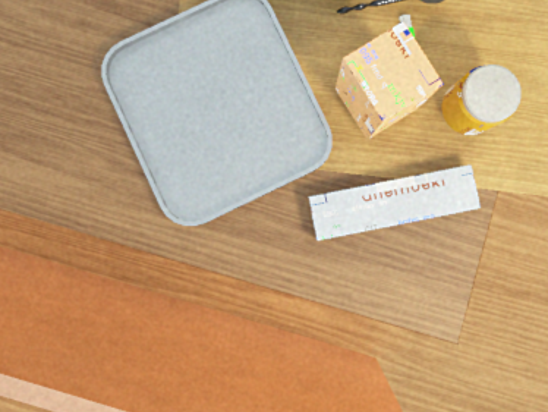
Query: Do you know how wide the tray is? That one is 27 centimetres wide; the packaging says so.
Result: 27 centimetres.
